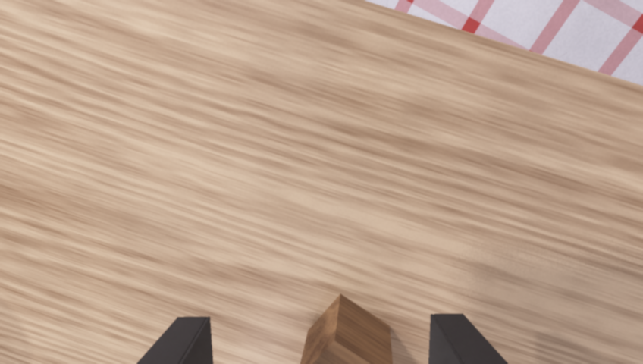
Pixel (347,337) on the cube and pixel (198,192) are 8.8 cm apart.
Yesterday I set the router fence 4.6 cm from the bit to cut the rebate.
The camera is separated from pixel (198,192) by 14.6 cm.
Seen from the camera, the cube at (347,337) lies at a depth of 13.2 cm.
